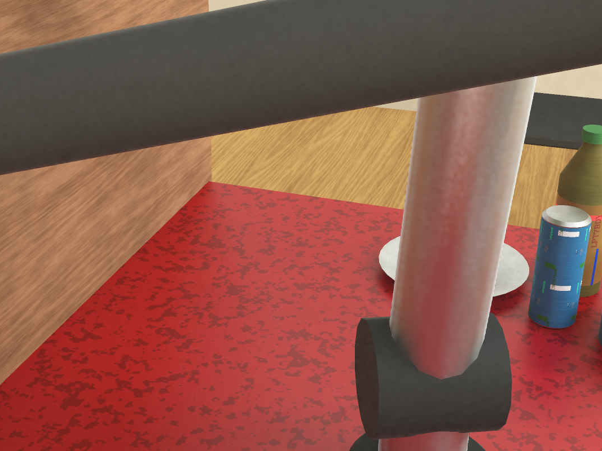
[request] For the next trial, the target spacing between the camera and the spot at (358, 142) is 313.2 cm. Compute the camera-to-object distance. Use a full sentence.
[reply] In camera coordinates, the spot at (358, 142) has a depth of 405.5 cm.
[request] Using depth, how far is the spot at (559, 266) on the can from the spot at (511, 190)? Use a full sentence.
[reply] The direct distance between the spot at (559, 266) on the can and the spot at (511, 190) works out to 42.6 cm.
